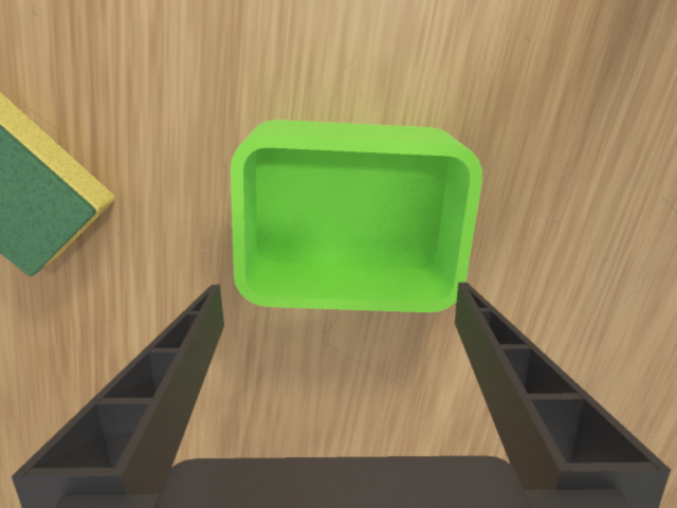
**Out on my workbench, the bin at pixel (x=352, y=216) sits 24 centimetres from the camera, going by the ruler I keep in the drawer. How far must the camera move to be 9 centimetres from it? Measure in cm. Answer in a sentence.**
That would be 15 centimetres.

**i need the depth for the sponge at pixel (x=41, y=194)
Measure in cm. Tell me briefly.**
20.9 centimetres.

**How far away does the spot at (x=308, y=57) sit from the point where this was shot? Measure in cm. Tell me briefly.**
21.5 centimetres.

